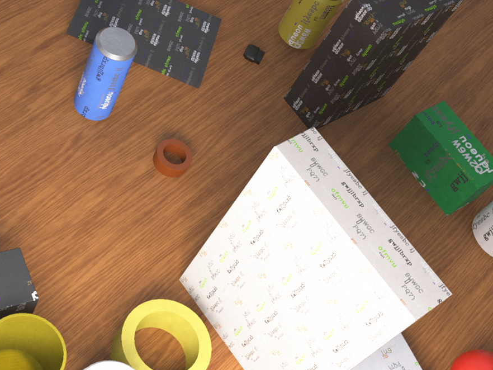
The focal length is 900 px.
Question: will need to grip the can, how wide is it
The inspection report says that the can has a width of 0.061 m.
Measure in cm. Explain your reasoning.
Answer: Physical span ≈ 6.1 cm (your figure)
No estimate is needed, so the answer is 6.1 cm.
